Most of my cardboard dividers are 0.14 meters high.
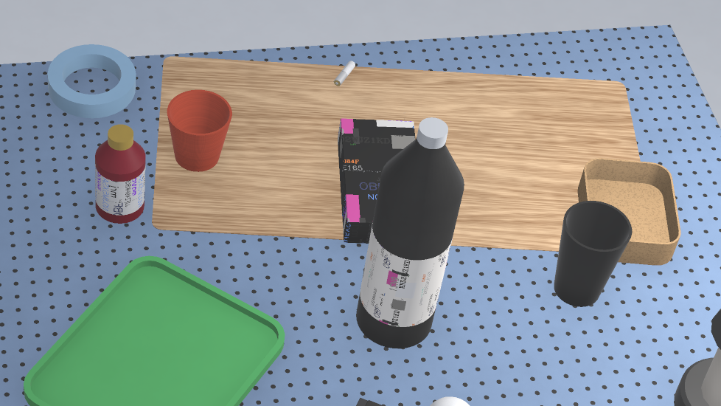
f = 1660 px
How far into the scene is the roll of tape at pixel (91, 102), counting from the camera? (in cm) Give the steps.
True span ≈ 11.1 cm
Opposite edges: (48, 81), (135, 81)
Apparent span = 135 - 48 = 87 px
Distance = focal length × true span / apparent span = 1660 × 11.1 / 87 = 211.8 cm
